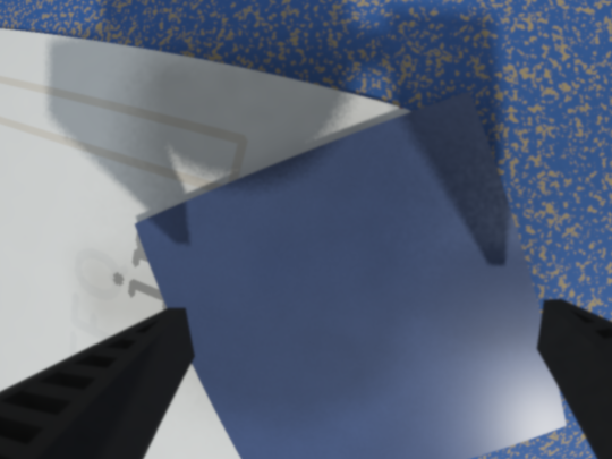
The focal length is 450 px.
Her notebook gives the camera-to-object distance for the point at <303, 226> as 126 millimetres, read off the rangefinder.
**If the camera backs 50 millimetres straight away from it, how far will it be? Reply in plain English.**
Going by the figure you gave, it's 176 millimetres.

